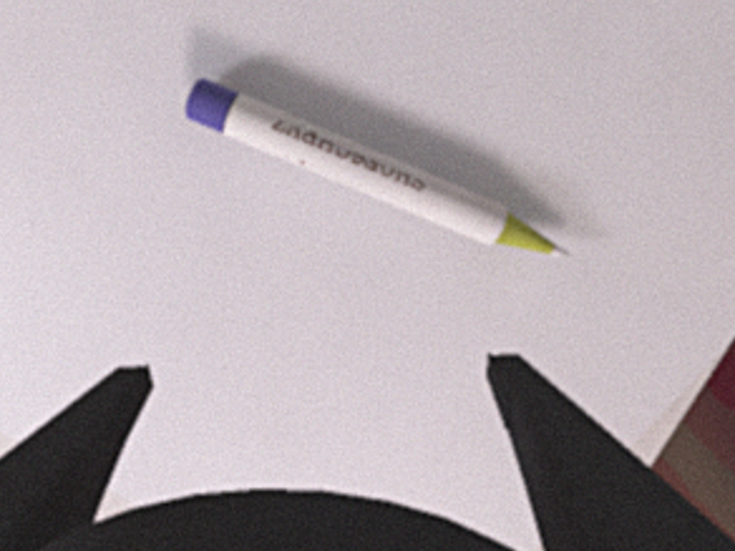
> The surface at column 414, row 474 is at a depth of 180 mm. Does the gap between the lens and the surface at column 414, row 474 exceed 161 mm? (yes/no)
yes
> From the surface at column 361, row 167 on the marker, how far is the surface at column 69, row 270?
97 mm
